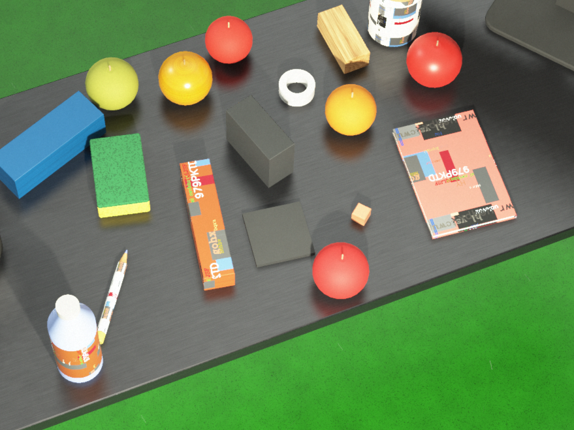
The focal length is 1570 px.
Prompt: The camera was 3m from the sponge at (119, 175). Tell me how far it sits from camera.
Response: 3m

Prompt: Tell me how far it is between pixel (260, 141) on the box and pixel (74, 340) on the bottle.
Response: 0.55m

